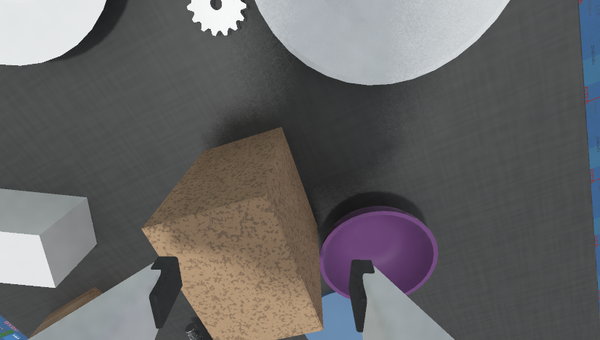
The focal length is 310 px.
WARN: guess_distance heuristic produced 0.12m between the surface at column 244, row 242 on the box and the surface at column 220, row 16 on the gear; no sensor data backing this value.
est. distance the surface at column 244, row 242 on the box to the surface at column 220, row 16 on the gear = 0.127m.
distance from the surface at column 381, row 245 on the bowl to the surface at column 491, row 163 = 0.1m.
